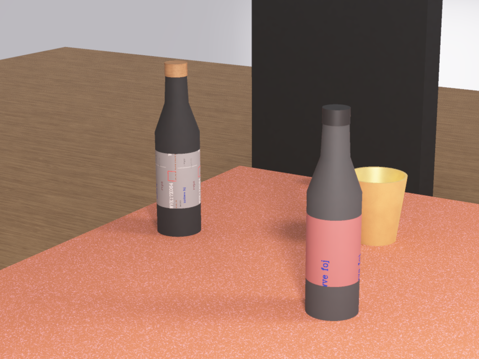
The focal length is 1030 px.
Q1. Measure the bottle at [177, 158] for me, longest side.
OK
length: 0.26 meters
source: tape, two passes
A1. 0.26 meters

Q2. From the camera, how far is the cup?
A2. 1.46 meters

